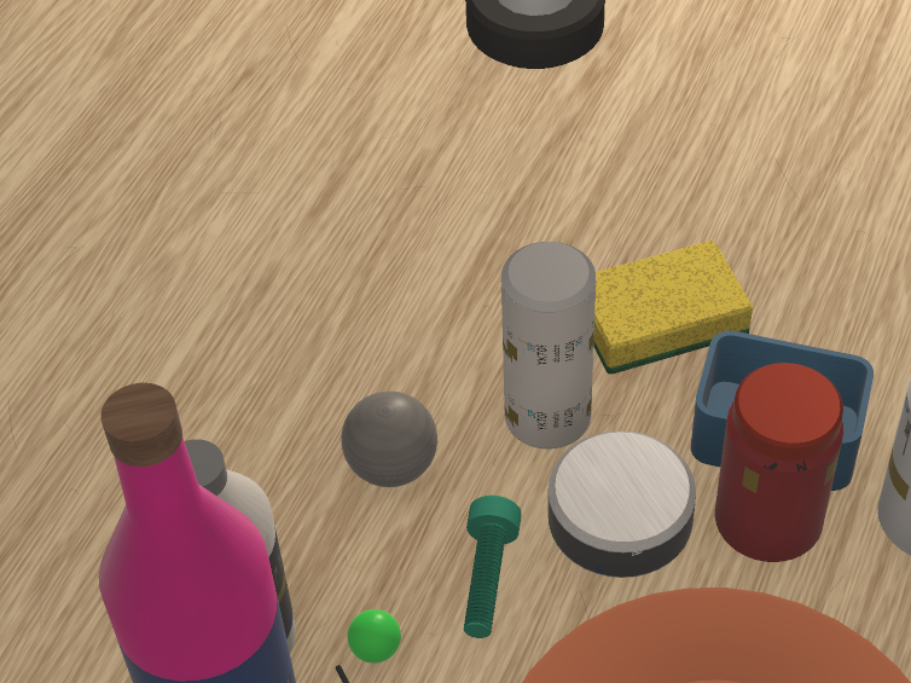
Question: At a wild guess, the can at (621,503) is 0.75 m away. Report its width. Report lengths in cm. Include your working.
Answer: Distance from the camera: about 101.0 cm
Endpoints: (549, 501), (694, 507)
Apparent size = sqrt((694 - 549)^2 + (507 - 501)^2) = 145 px
Focal length: about 1770 px
Actual size = distance from the camera * apparent size / focal length = 101.0 * 145 / 1770 = 8.3 cm
